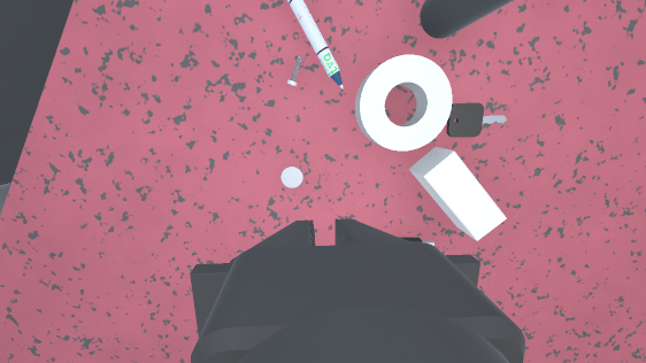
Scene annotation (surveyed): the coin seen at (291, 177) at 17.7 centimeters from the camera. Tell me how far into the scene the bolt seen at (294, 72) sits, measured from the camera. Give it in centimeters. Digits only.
15.9
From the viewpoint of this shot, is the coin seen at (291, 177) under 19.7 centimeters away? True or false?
true
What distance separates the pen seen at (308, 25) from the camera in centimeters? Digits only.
15
